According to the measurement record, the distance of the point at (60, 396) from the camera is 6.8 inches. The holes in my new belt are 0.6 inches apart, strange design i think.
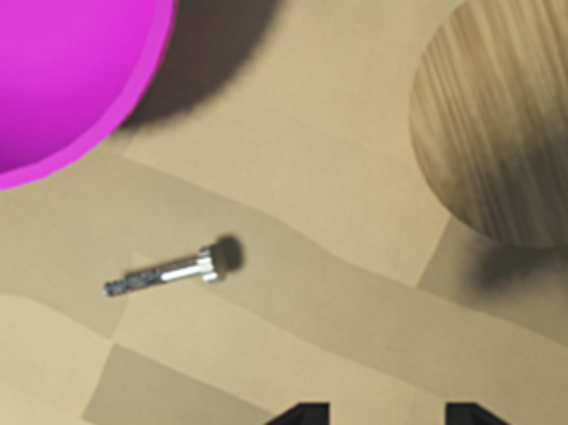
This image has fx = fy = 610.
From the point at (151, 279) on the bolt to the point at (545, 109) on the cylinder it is 3.9 inches.
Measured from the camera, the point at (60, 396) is 6.8 inches away.
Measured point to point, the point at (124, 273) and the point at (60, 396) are 1.6 inches apart.
